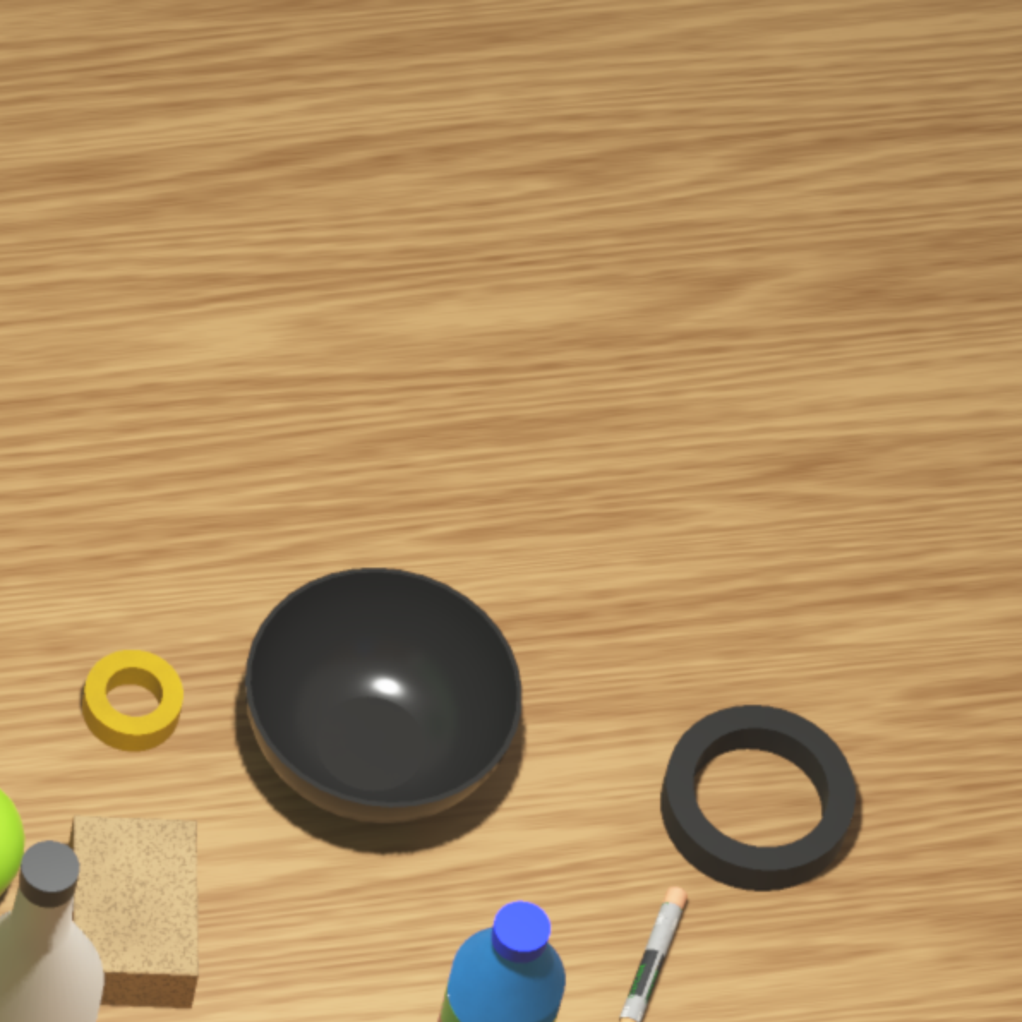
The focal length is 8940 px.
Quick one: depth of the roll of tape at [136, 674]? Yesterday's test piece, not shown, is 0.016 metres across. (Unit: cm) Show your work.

Physical size ≈ 5.5 cm
Edge pixels: (83, 700), (182, 700)
Apparent size = 182 − 83 = 99 px
Depth = focal length × physical size / apparent size = 8940 × 5.5 / 99 = 496.7 cm
